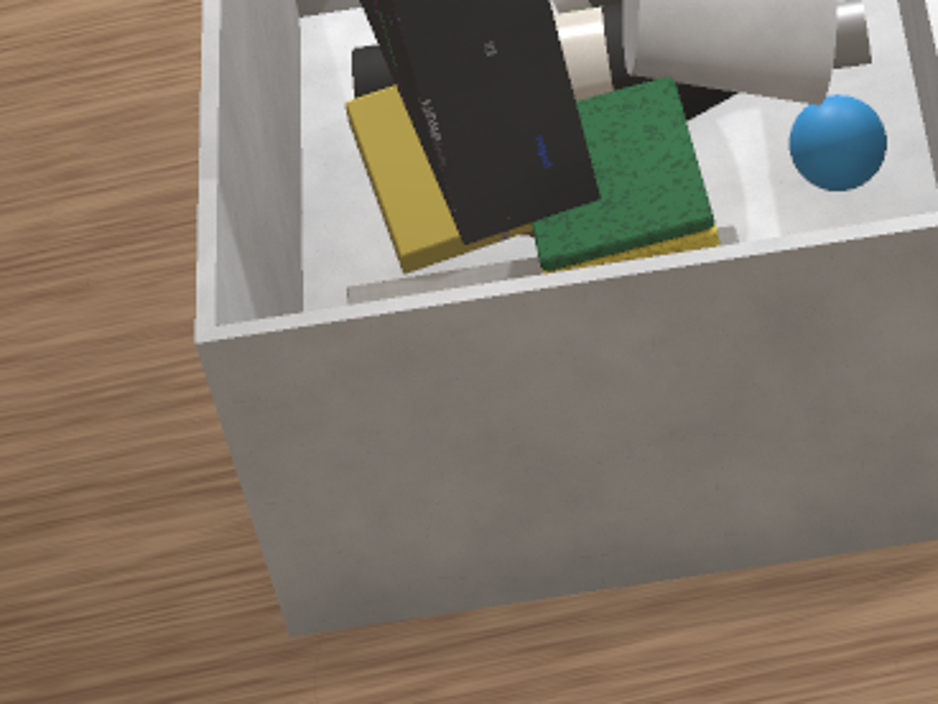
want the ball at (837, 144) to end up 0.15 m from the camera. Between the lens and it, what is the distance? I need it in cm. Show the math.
Physical span ≈ 4.1 cm
Edges: (791, 142), (885, 142)
Span in pixels = 885 - 791 = 94 px
Focal length ≈ 3540 px
Depth = focal length · physical span / span in pixels = 3540 · 4.1 / 94 = 154.4 cm
